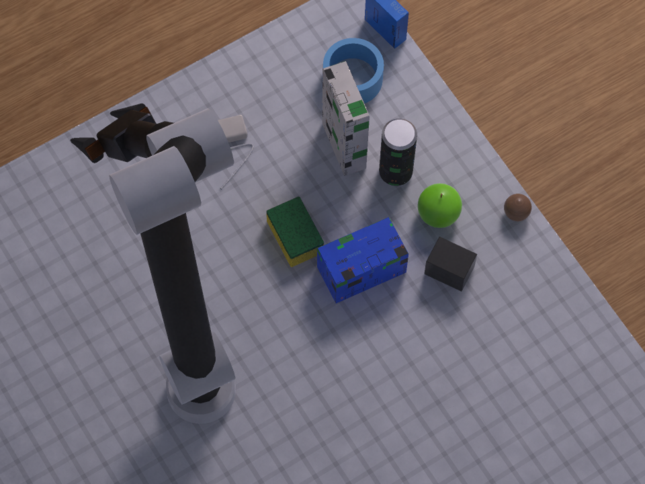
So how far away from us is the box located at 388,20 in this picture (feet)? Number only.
9.4
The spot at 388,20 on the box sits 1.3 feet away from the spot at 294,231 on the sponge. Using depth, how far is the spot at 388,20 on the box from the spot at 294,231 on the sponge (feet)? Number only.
1.3
